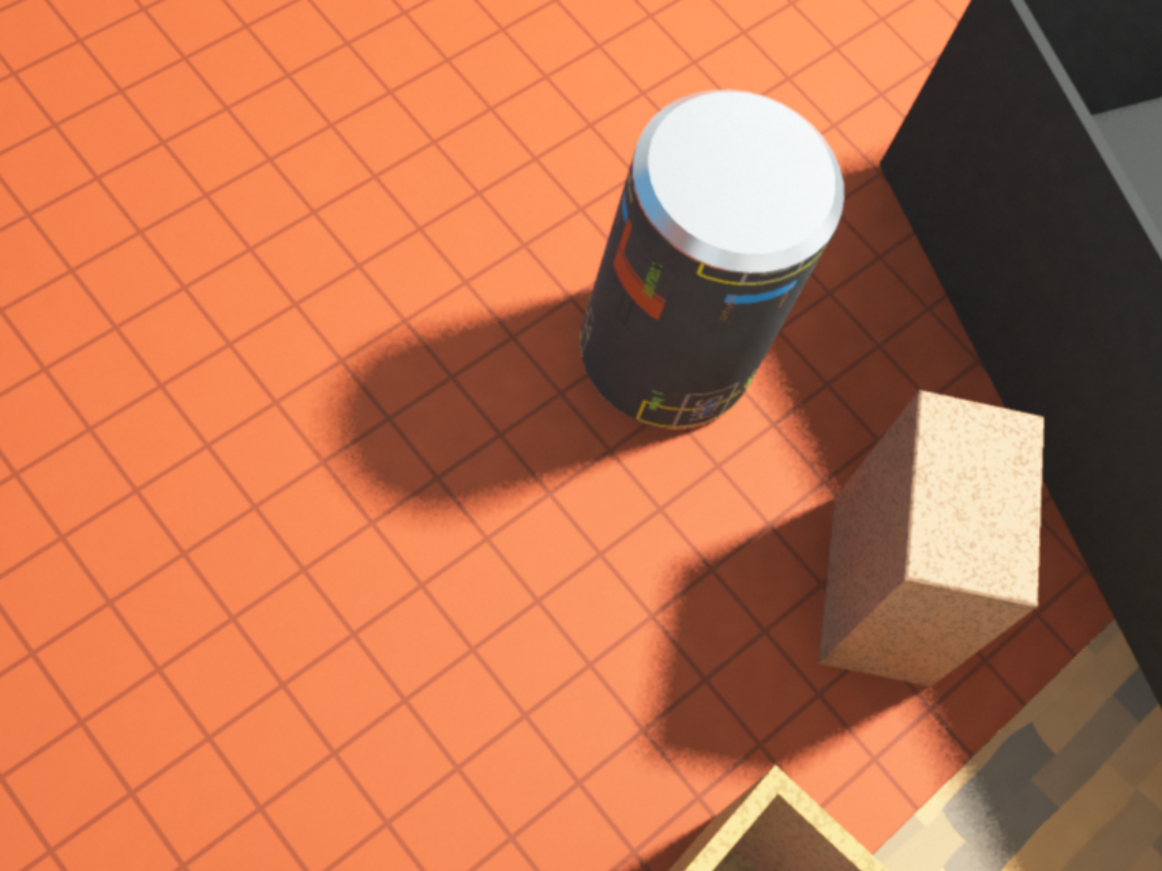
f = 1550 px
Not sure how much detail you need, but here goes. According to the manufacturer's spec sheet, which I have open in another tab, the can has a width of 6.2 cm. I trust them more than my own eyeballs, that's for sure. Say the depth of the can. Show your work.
Real size = 6.2 cm (as stated)
Edges: (616, 215), (792, 304)
Size in the image = √((792 - 616)² + (304 - 215)²) = 197 px
Distance = focal length · real size / size in the image = 1550 · 6.2 / 197 = 48.8 cm
